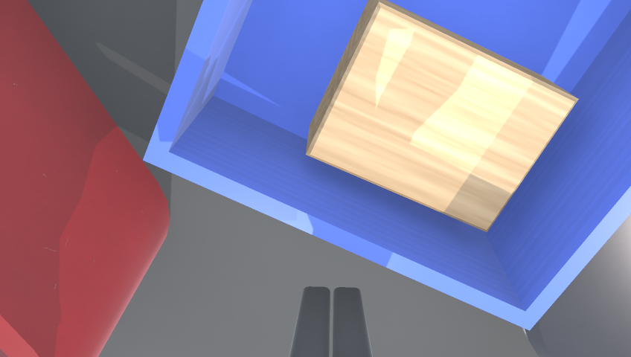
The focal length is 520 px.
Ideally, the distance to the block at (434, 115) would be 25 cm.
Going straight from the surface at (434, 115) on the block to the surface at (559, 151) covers 4.6 cm.
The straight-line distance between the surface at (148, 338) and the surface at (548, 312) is 15.5 cm.
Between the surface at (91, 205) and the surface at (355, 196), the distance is 7.6 cm.
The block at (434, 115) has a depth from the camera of 14.1 cm.
